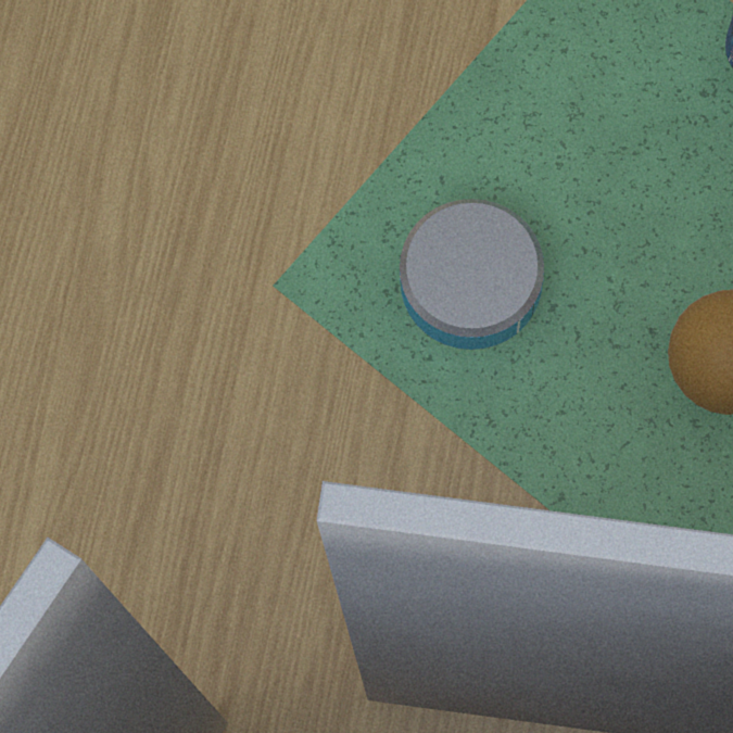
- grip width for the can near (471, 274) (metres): 0.08
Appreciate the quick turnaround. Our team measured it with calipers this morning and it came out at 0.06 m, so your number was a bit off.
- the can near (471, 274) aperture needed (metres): 0.06
